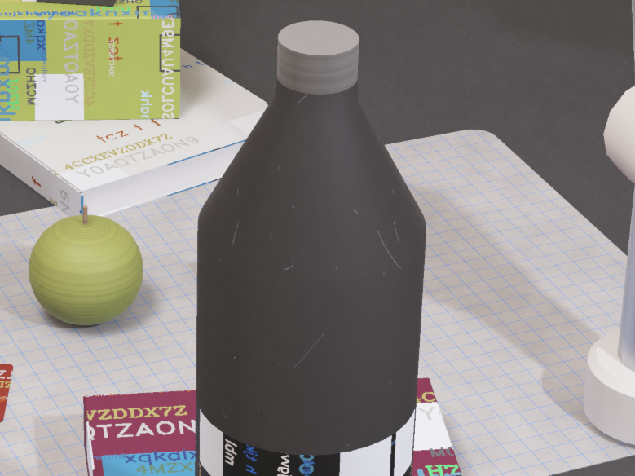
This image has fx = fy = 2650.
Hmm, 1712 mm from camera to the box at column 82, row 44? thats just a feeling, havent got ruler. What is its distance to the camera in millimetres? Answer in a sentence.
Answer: It's roughly 1526 mm from the lens.
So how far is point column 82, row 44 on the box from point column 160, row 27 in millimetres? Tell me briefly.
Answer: About 46 mm, straight-line.
